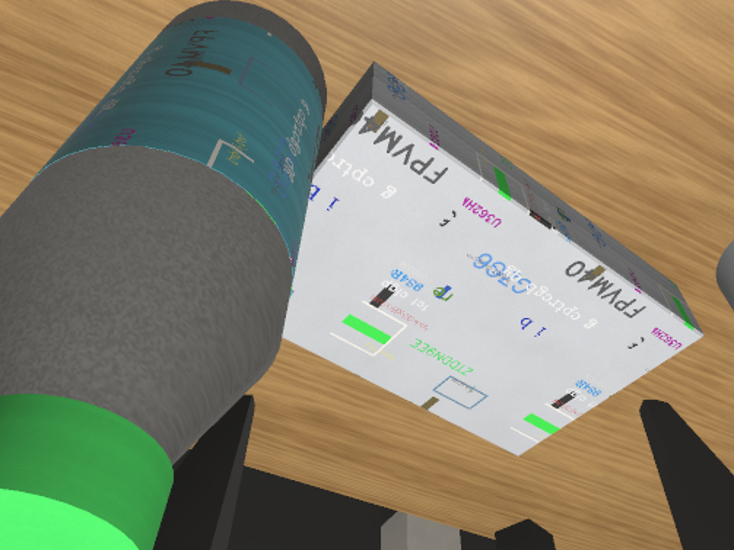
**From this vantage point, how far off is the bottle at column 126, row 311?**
About 89 mm.

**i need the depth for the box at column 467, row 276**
About 195 mm.

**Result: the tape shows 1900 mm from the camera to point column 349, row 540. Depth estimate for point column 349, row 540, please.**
1900 mm.

